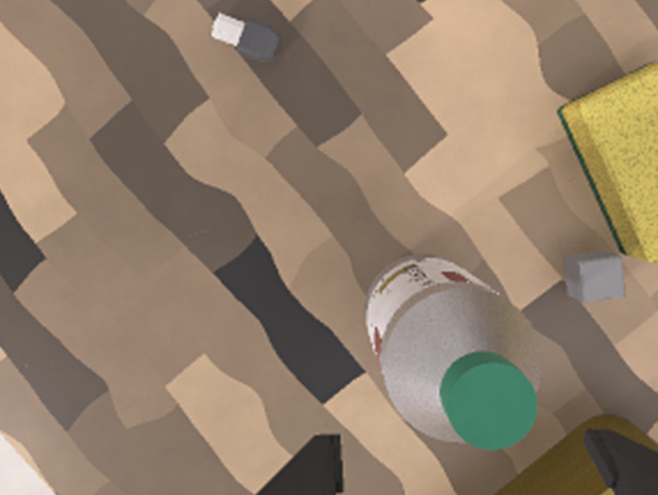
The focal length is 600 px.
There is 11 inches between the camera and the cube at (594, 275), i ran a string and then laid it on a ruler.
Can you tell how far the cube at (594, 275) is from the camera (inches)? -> The distance between the lens and the cube at (594, 275) is 11 inches.
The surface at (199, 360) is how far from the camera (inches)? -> The surface at (199, 360) has a depth from the camera of 11.8 inches.
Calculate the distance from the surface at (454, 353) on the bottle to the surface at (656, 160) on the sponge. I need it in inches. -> The vector from the surface at (454, 353) on the bottle to the surface at (656, 160) on the sponge has a length of 5.6 inches.
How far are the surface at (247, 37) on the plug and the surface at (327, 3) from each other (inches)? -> In the real scene, the surface at (247, 37) on the plug and the surface at (327, 3) are separated by 1.7 inches, point to point.
